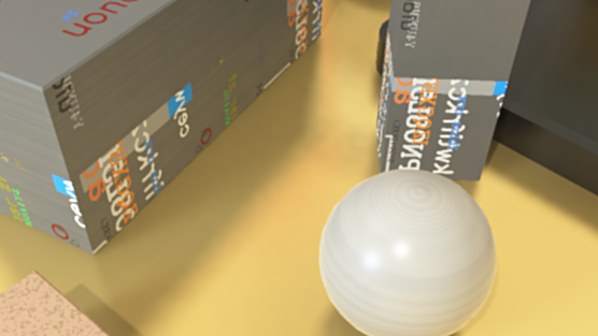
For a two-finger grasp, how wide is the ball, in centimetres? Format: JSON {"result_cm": 5.4}
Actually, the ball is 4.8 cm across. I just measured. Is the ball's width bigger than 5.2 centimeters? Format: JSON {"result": false}
